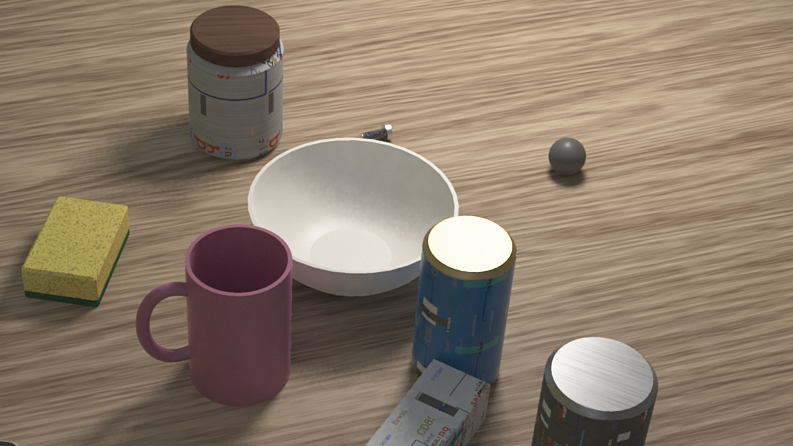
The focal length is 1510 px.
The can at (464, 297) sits 40.8in from the camera.
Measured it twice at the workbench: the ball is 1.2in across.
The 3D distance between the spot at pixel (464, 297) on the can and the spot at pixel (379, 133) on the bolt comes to 12.1in.
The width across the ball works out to 1.2in.
